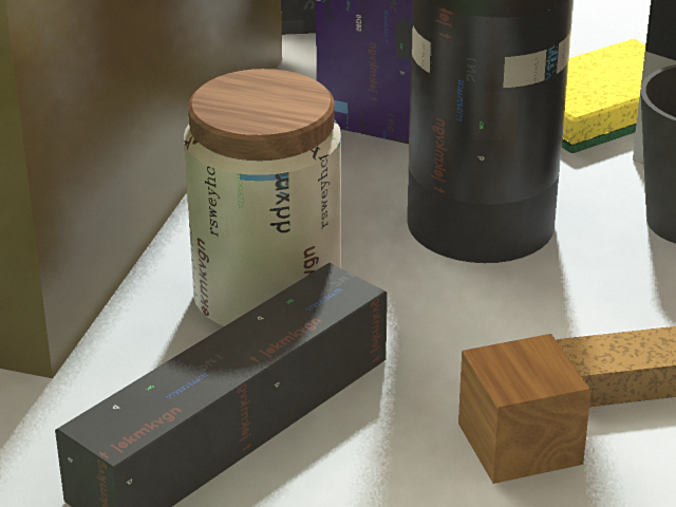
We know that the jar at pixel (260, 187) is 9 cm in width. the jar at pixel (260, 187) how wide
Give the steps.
Actual size ≈ 9.0 cm, as given
Answer: 9.0 cm
